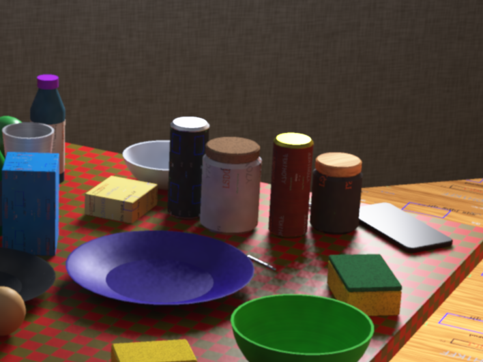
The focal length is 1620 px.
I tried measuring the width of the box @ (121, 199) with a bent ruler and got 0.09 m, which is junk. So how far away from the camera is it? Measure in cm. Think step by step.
Physical size ≈ 9.8 cm
Edge pixels: (86, 193), (154, 205)
Size in the image = √((154 - 86)² + (205 - 193)²) = 69 px
Depth = focal length · physical size / size in the image = 1620 · 9.8 / 69 = 230.1 cm
